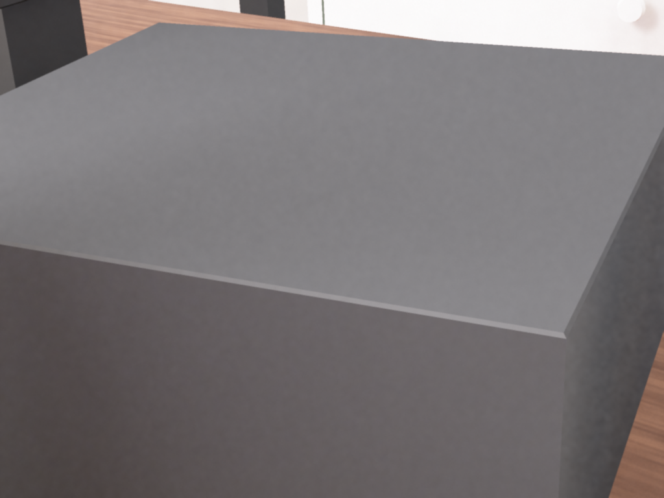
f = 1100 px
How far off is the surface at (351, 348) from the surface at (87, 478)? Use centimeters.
9.7
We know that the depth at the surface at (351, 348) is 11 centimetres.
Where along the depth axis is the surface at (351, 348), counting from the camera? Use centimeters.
11
